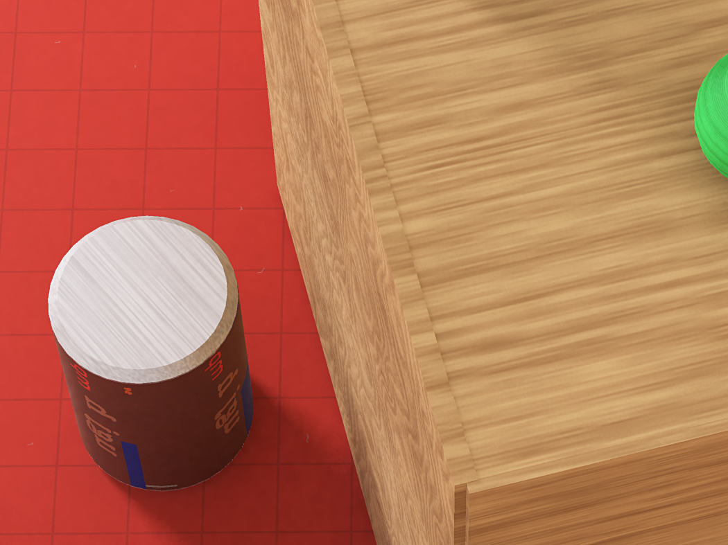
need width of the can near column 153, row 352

About 7.2 centimeters.

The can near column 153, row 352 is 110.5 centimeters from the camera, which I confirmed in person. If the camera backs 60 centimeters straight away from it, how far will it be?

It works out to 170.5 centimeters.

